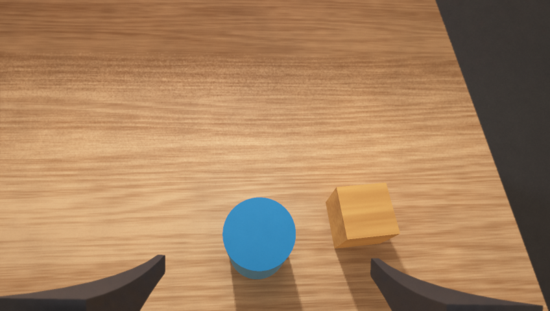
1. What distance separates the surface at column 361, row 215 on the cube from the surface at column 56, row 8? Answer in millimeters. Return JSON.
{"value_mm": 359}
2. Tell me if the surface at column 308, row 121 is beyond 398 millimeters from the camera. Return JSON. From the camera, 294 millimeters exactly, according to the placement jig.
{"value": false}
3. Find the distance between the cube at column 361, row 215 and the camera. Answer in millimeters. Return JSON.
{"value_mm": 221}
